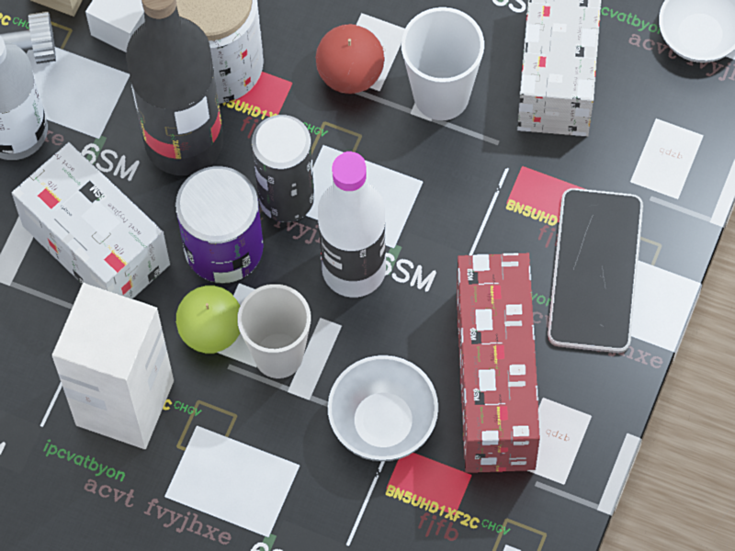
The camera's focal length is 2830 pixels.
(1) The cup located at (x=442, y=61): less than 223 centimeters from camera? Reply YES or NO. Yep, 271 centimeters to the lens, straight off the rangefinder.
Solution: NO.
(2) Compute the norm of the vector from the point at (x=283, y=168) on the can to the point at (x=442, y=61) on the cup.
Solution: I get 24 centimeters.
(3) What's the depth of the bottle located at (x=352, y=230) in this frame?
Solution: That's 251 centimeters.
